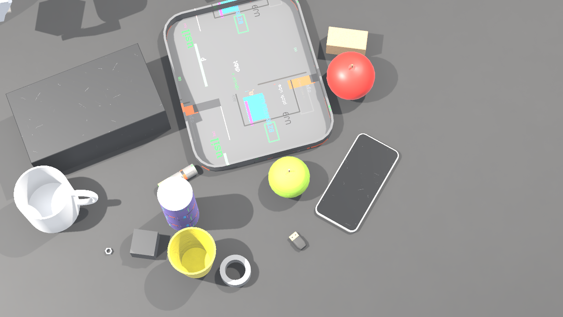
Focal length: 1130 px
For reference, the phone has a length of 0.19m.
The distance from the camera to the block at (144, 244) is 2.16m.
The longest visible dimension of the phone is 0.19m.
